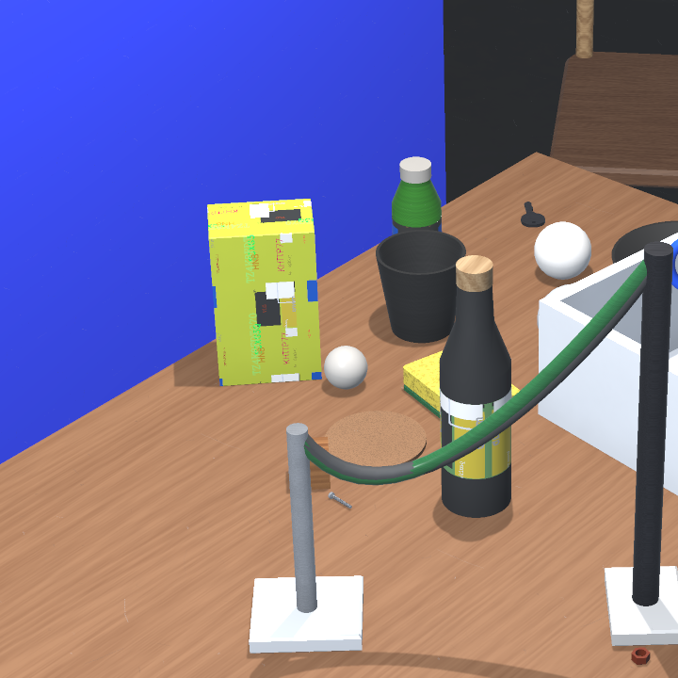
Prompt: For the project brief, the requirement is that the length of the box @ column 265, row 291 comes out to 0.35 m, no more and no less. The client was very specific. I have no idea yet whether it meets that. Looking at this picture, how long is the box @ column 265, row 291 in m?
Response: 0.17 m

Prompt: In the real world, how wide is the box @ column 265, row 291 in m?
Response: 0.09 m

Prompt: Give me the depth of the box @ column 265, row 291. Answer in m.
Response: 2.14 m

